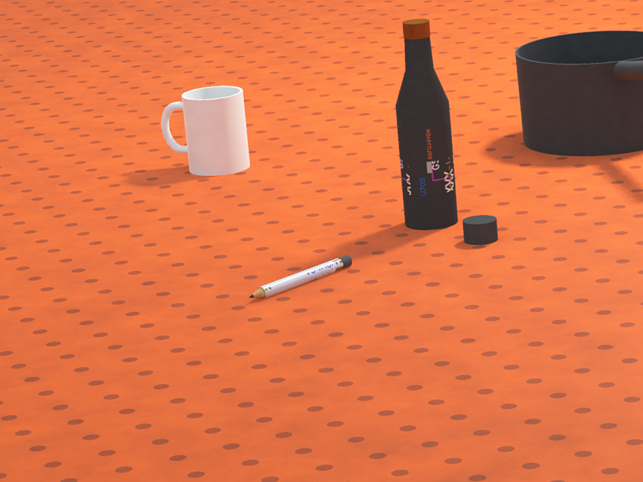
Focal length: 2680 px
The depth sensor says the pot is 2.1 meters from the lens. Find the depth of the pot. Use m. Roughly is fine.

2.1 meters

